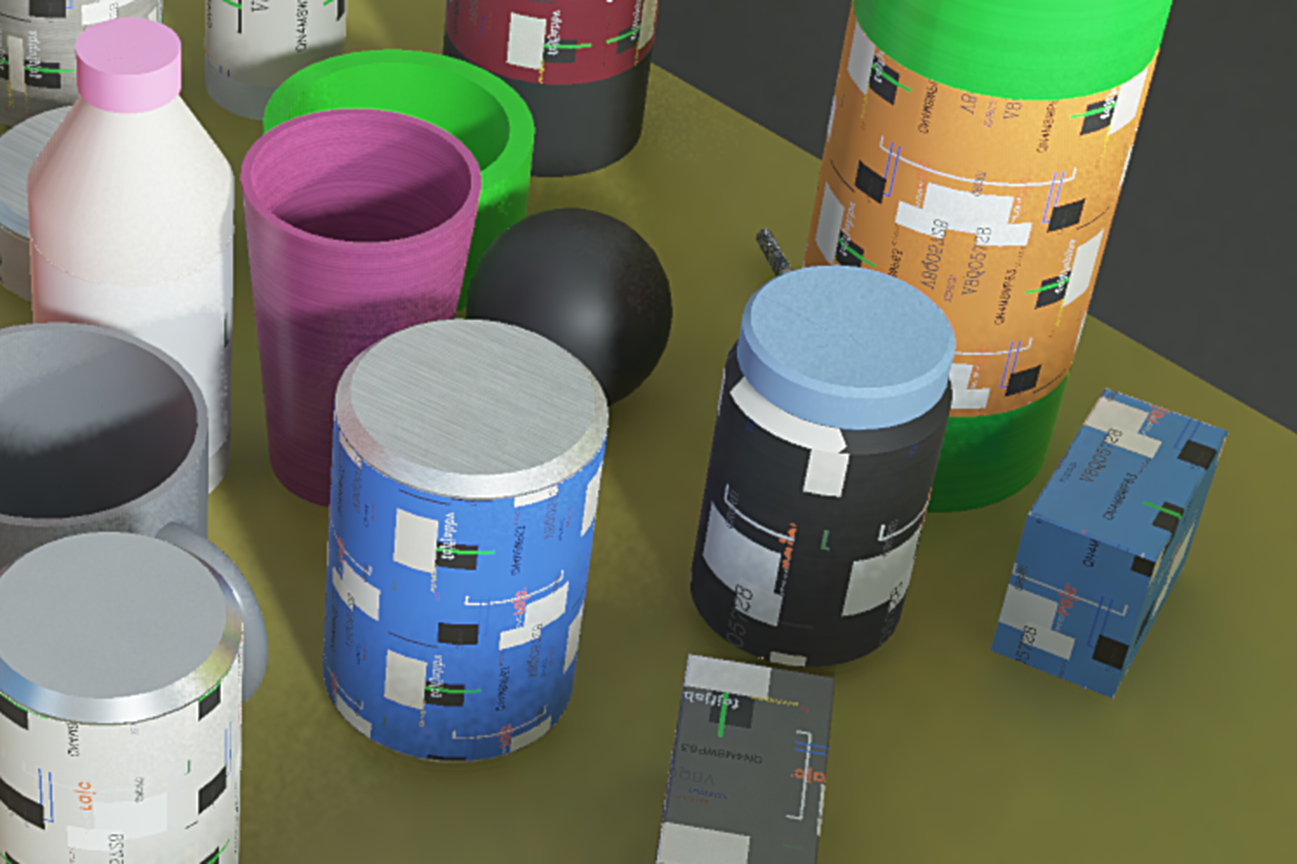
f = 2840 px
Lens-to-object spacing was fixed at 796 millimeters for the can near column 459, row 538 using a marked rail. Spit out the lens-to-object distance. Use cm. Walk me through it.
Depth = 79.6 cm (as stated)
There's nothing to calculate: the depth is 79.6 cm.
